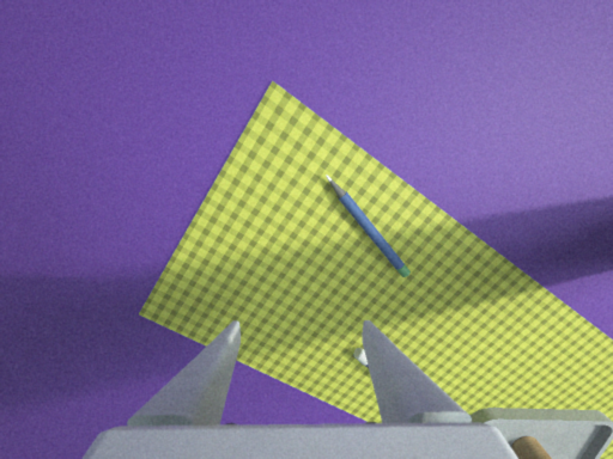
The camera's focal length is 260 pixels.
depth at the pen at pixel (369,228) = 19 centimetres
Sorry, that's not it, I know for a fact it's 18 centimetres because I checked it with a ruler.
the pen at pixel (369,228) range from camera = 18 centimetres
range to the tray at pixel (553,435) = 27 centimetres
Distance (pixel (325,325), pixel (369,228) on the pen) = 9 centimetres
